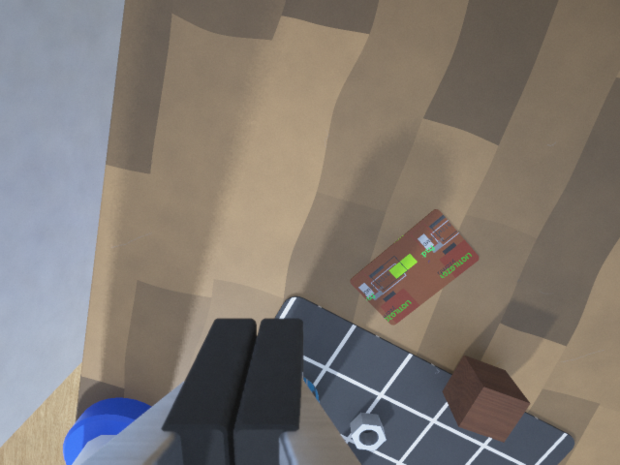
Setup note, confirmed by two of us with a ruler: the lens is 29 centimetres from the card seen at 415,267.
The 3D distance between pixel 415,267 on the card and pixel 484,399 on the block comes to 11 centimetres.
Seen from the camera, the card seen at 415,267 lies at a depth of 29 centimetres.
